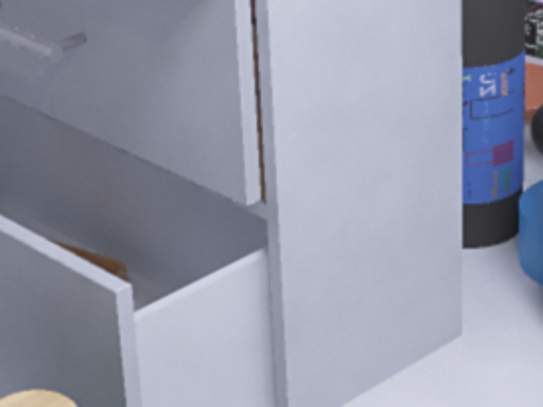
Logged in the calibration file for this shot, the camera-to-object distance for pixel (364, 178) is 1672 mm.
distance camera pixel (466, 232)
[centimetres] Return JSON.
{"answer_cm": 199.8}
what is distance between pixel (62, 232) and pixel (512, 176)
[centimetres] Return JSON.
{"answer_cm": 49.2}
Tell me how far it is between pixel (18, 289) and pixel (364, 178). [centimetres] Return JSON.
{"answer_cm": 32.3}
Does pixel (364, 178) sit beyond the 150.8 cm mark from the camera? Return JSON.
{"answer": true}
